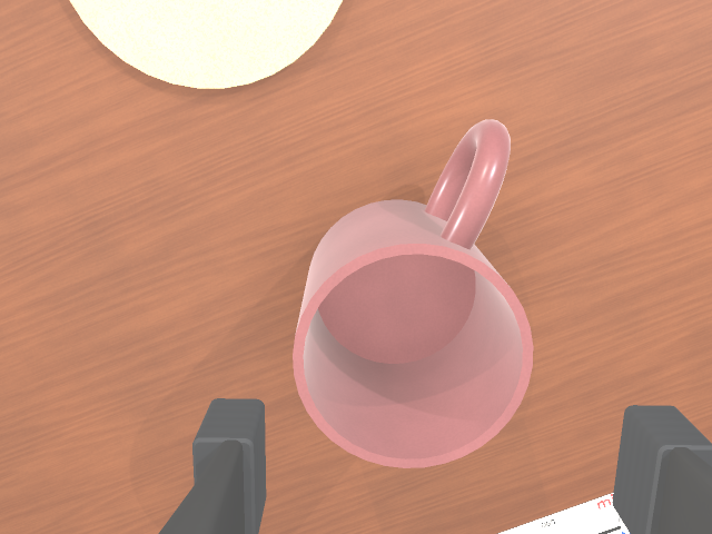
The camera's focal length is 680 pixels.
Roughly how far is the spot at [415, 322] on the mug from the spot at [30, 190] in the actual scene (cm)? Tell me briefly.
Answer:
About 15.4 centimetres, straight-line.
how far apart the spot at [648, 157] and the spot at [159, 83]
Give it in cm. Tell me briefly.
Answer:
~18.3 centimetres
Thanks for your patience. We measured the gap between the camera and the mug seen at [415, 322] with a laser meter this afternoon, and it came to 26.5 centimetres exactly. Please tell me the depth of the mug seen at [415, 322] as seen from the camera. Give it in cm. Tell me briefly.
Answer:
Depth: 26.5 centimetres.
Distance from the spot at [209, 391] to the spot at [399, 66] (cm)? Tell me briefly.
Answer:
14.8 centimetres
